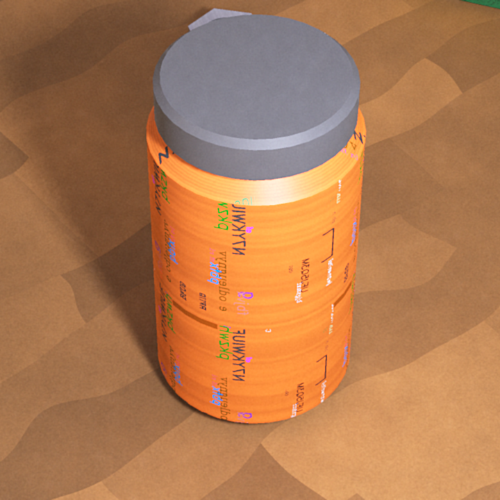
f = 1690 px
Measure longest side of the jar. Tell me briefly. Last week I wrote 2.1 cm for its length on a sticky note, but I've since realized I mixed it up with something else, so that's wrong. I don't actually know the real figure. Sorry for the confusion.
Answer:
It comes to about 12.7 cm.
